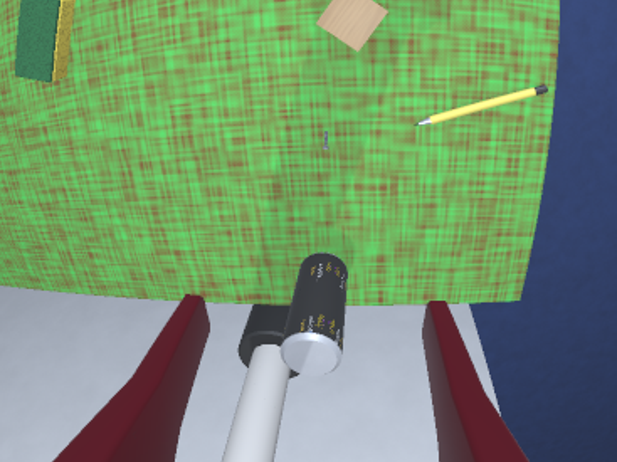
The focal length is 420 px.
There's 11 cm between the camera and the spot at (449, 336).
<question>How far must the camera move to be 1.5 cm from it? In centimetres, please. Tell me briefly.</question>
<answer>Going by the figure you gave, it's 9.5 cm.</answer>
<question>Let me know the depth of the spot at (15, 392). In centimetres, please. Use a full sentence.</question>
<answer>In camera coordinates, the spot at (15, 392) has a depth of 61.5 cm.</answer>
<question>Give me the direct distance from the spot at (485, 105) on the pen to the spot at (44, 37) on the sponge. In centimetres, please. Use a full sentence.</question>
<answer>A string stretched from the spot at (485, 105) on the pen to the spot at (44, 37) on the sponge would measure 44.5 cm.</answer>
